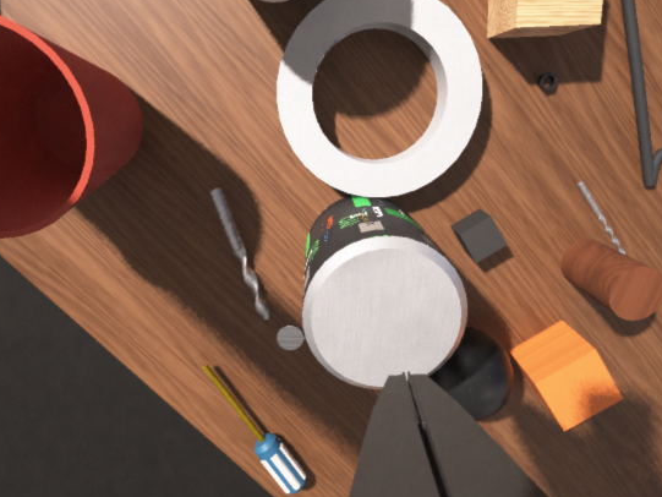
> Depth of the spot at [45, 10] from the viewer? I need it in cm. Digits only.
27.3
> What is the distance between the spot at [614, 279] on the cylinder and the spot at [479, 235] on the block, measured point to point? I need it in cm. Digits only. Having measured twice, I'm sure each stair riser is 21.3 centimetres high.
7.7
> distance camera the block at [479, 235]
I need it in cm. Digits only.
29.6
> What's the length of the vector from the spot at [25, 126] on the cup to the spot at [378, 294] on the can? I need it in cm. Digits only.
22.5
